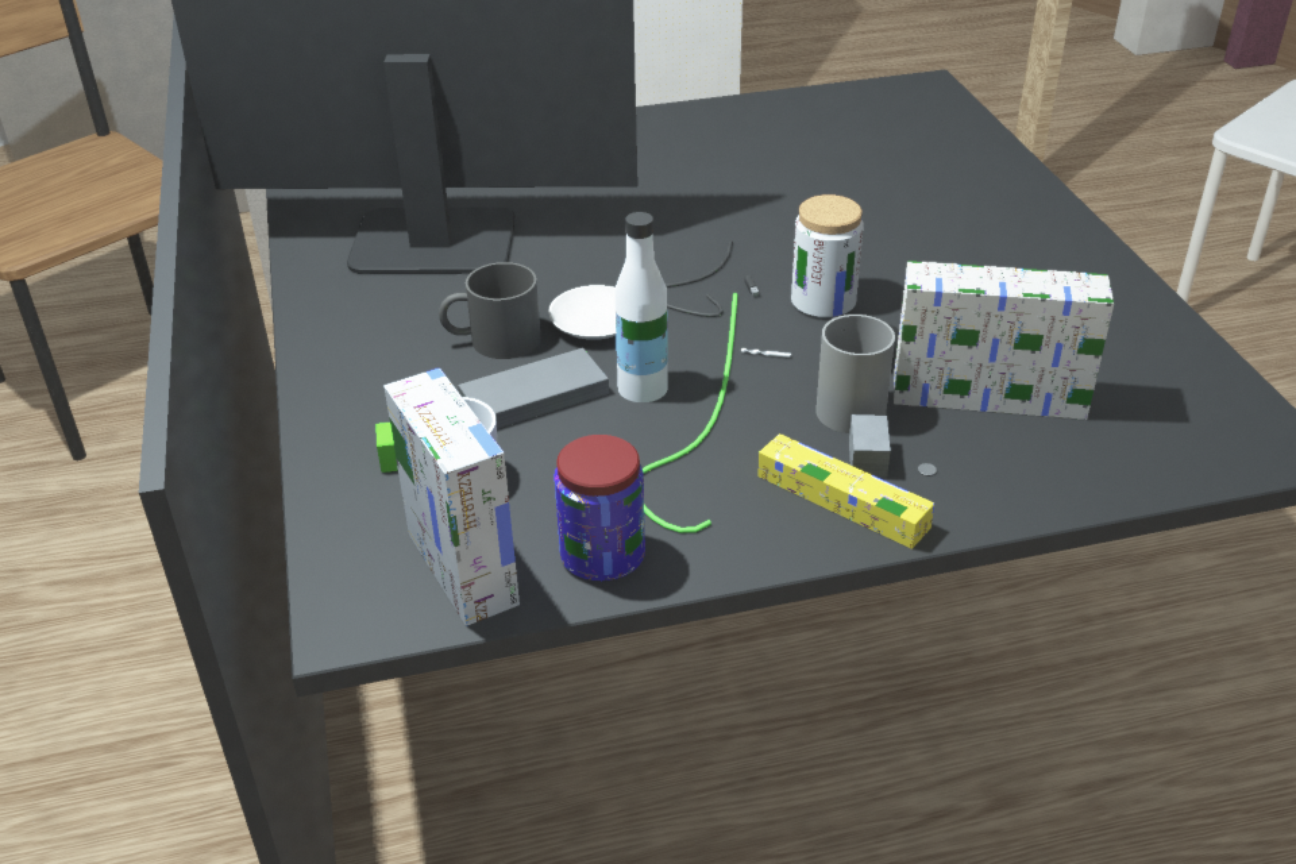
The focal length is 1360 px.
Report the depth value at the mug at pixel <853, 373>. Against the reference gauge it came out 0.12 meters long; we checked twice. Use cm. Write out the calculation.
Real span = 12.0 cm (as stated)
Endpoints: (847, 433), (860, 314)
Span in the image = √((860 - 847)² + (433 - 314)²) = 120 px
Depth = focal length × real span / span in the image = 1360 × 12.0 / 120 = 136.0 cm
